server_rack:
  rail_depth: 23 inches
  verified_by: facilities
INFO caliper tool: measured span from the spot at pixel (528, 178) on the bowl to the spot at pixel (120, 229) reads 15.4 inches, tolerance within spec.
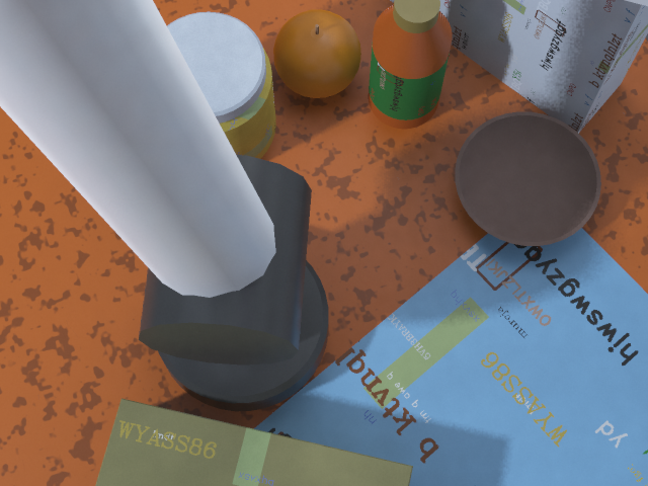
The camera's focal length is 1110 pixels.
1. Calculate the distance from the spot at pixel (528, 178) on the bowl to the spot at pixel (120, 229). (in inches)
15.4 inches
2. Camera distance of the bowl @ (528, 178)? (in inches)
32.2 inches
